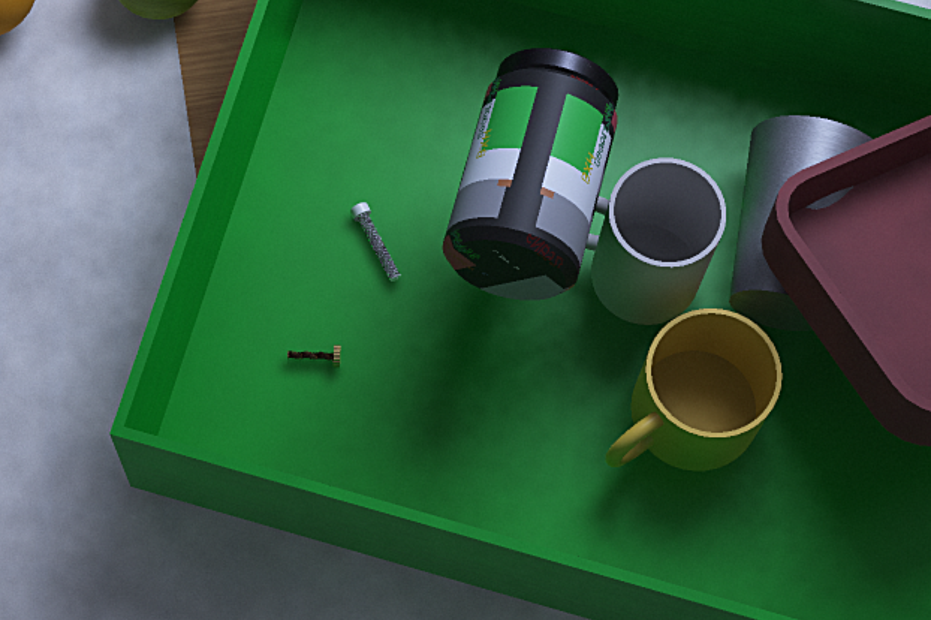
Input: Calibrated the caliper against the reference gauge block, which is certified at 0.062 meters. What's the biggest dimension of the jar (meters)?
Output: 0.15 meters
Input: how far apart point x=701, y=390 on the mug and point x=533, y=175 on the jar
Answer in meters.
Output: 0.21 meters
